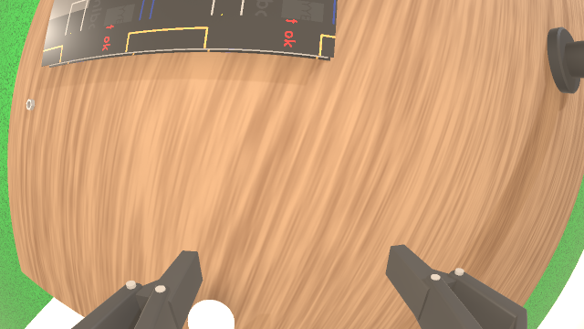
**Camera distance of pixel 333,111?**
165 millimetres

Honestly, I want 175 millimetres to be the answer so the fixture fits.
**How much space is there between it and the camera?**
165 millimetres

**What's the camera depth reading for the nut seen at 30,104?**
133 millimetres

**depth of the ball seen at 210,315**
159 millimetres

